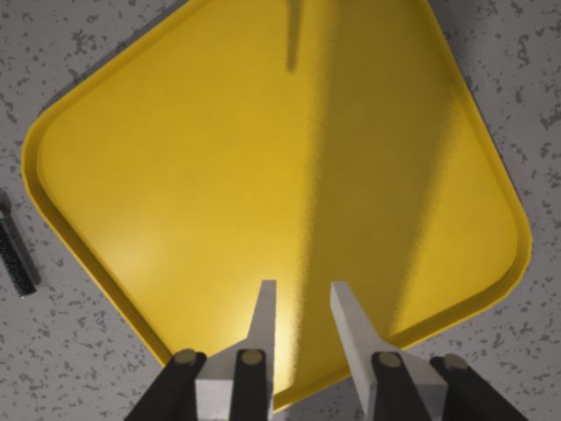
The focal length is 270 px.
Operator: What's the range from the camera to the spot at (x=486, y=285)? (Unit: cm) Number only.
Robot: 21.8
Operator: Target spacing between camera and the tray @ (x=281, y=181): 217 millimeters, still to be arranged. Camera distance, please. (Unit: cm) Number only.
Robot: 20.5
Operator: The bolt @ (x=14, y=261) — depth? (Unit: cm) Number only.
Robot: 21.5
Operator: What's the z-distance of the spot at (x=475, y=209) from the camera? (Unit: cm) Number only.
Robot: 20.5
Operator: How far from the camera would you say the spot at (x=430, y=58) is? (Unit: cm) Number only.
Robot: 18.5
